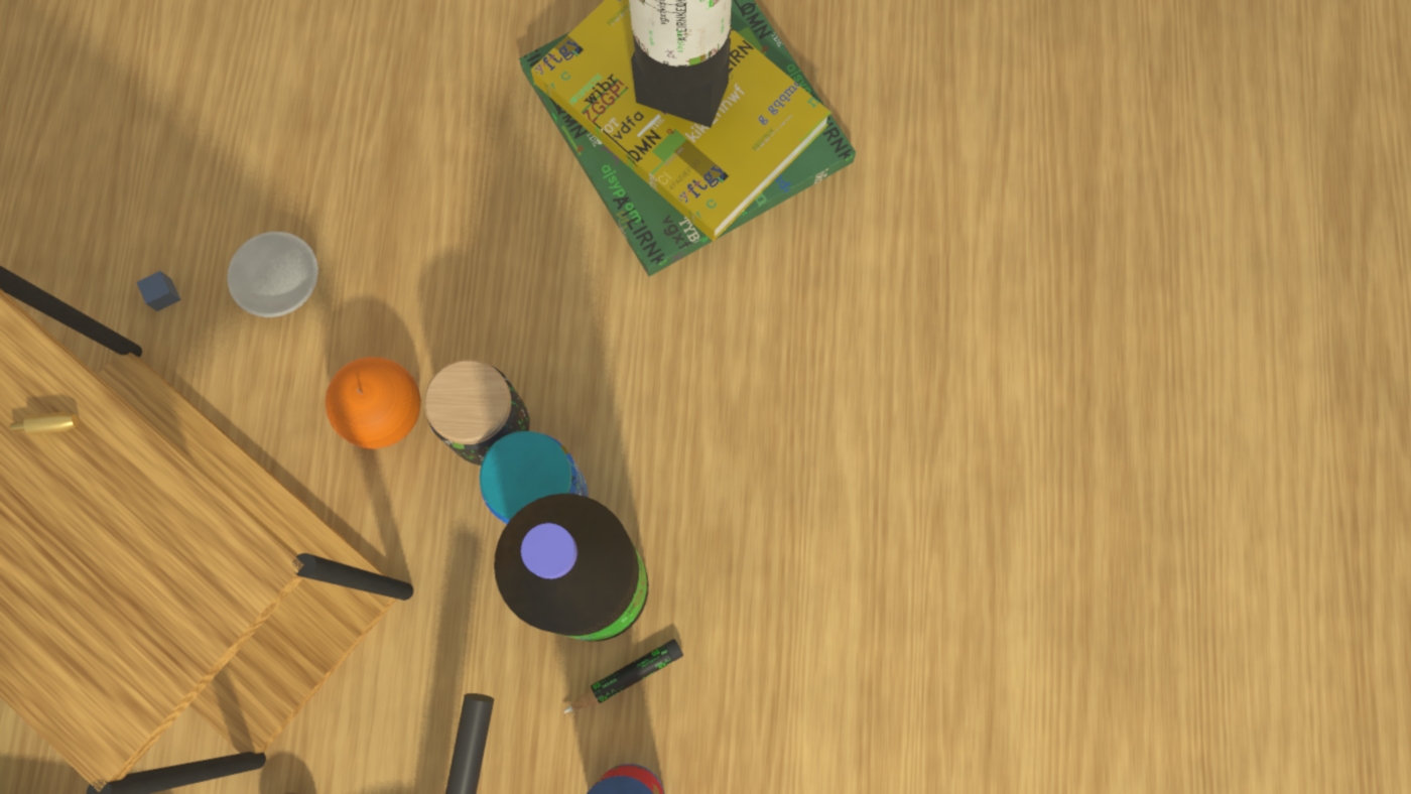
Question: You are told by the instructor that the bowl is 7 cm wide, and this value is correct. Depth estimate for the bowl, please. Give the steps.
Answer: Physical span = 7.0 cm, as given
Opposite edges: (231, 294), (313, 253)
Span in the image = sqrt((313 - 231)^2 + (294 - 253)^2) = 92 px
Focal length: about 1170 px
Depth = focal length * physical span / span in the image = 1170 * 7.0 / 92 = 89.0 cm
